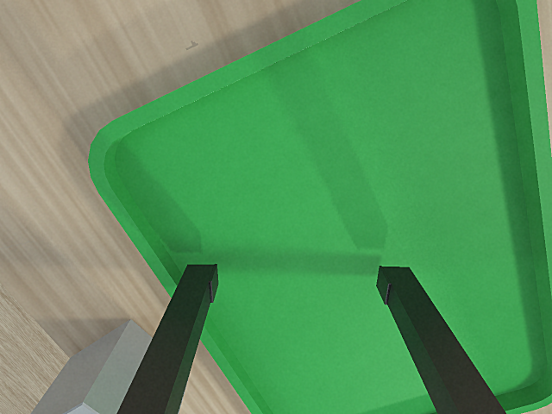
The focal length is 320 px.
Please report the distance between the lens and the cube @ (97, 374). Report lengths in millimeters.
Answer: The depth is 146 mm.
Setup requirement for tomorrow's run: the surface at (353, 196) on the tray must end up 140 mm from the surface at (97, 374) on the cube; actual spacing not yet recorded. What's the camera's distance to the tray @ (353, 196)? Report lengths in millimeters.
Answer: About 148 mm from the camera.
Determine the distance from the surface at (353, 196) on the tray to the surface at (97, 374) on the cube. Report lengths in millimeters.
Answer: 142 mm
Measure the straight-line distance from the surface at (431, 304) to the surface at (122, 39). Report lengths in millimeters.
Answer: Approximately 160 mm.
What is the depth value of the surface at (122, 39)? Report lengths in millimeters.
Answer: 125 mm or so.
